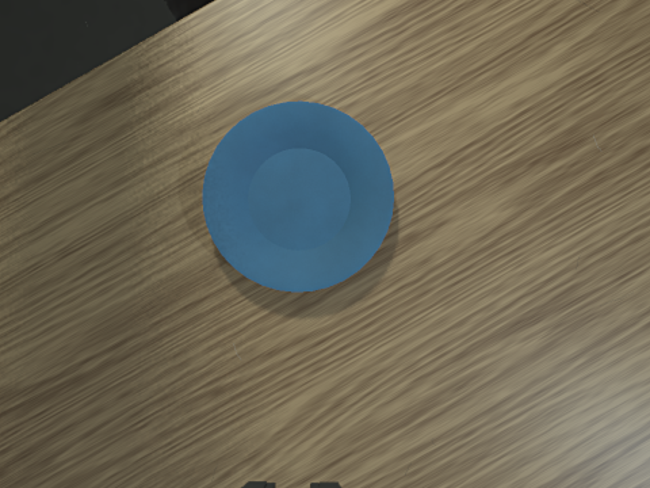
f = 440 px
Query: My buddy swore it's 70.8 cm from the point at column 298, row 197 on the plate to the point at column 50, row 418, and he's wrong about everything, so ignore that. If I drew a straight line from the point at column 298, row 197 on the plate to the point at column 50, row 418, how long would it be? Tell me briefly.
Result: Estimated: 25.4 cm.
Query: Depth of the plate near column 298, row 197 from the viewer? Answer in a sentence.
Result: I'd say 33.9 cm.
